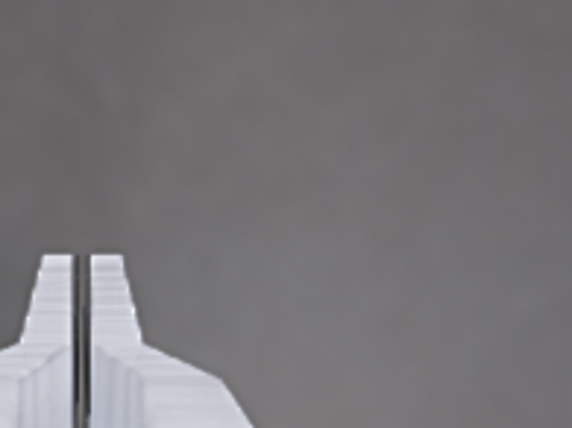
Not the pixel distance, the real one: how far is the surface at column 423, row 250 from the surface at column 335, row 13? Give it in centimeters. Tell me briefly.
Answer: Looks like 4.6 centimetres.
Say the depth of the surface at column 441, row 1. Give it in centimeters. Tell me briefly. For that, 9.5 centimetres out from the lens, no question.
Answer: The depth is 9.5 centimetres.
